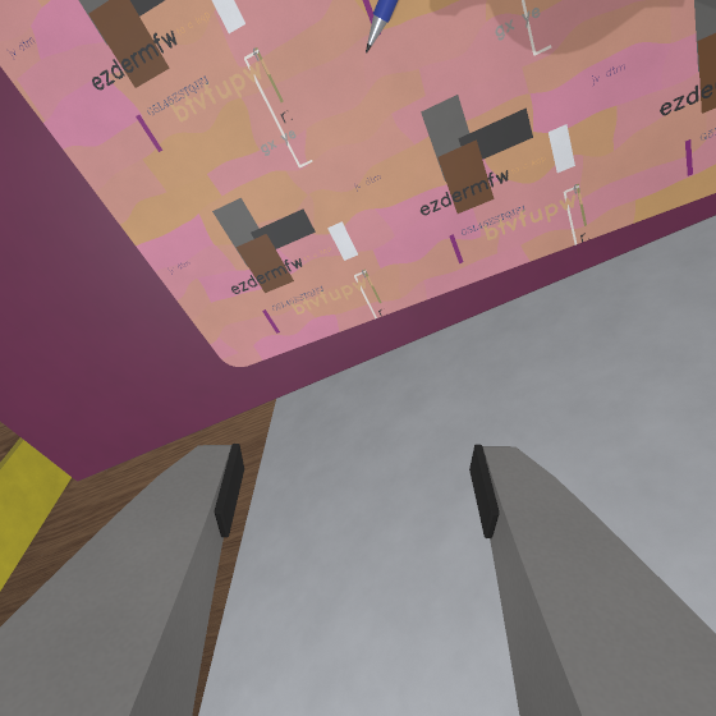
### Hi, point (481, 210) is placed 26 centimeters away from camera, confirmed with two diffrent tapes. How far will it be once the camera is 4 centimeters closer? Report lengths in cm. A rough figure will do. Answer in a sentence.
It works out to 22 centimeters.

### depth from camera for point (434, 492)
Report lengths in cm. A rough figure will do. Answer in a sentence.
That's 48 centimeters.

